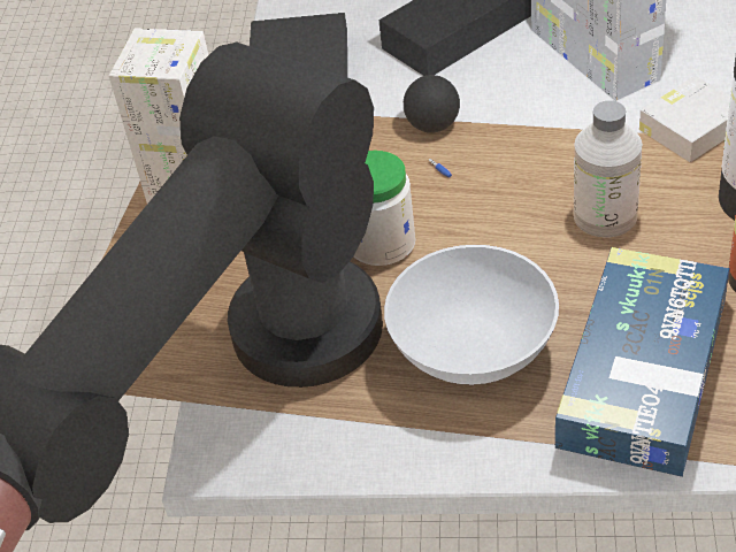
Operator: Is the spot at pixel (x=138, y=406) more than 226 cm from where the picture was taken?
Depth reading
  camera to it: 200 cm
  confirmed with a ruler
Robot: nope
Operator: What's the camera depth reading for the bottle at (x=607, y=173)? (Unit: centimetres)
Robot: 114 cm
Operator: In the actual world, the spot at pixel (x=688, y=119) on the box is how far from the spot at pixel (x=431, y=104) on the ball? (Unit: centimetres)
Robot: 24 cm
